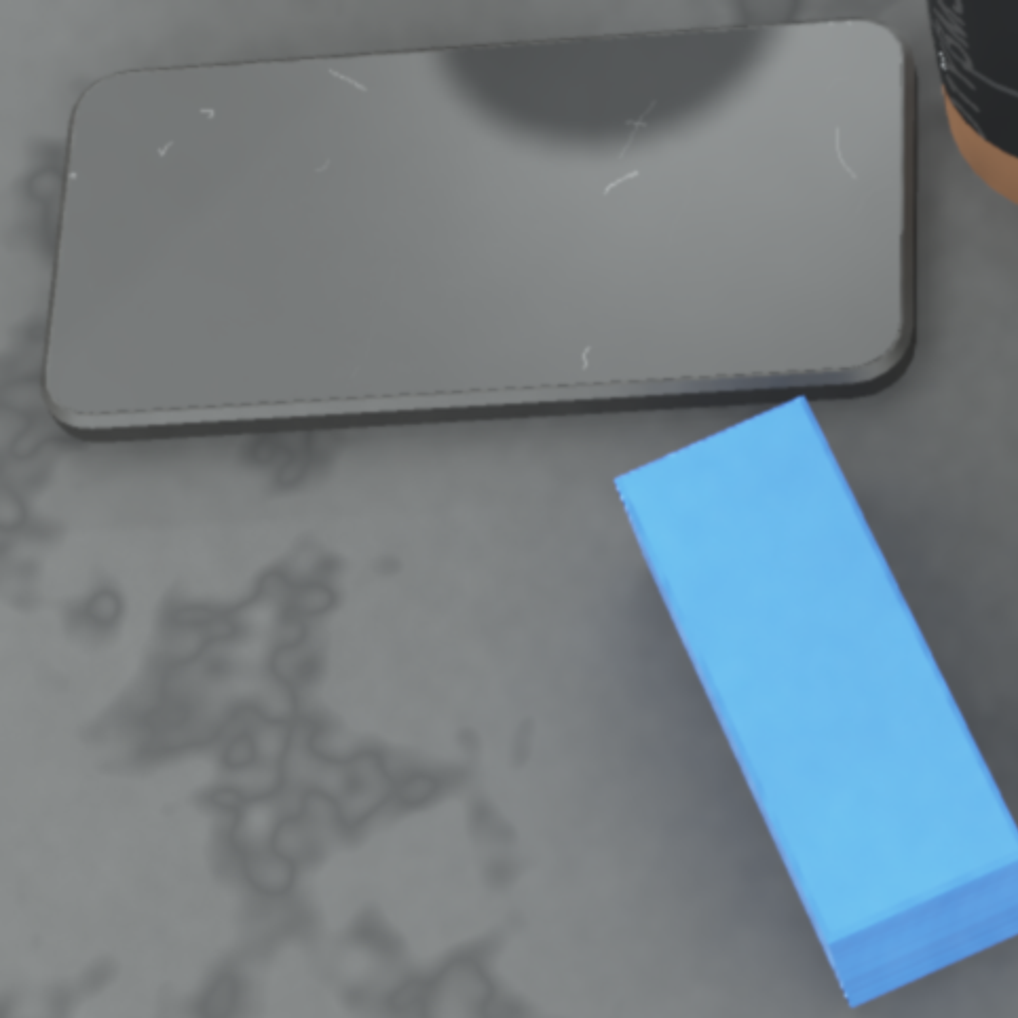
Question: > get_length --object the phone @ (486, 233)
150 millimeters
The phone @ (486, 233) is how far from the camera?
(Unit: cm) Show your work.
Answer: Actual size ≈ 15.0 cm (given)
Edges: (56, 254), (916, 204)
Apparent size = sqrt((916 - 56)^2 + (254 - 204)^2) = 861 px
Focal length ≈ 3800 px
Distance from the camera = focal length * actual size / apparent size = 3800 * 15.0 / 861 = 66.2 cm
